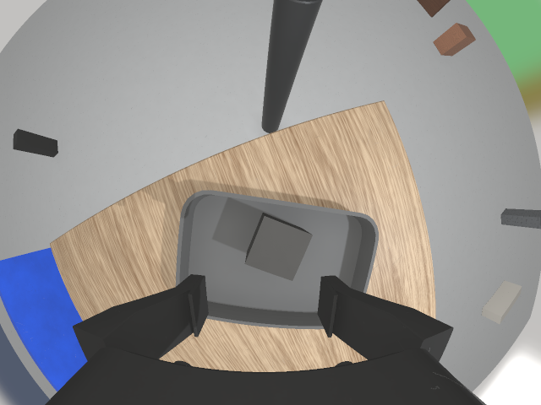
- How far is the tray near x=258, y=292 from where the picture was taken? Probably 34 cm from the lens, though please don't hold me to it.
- 26.1 cm
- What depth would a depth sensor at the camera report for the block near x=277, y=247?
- 20.8 cm
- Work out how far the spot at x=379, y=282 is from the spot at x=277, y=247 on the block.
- 18.9 cm
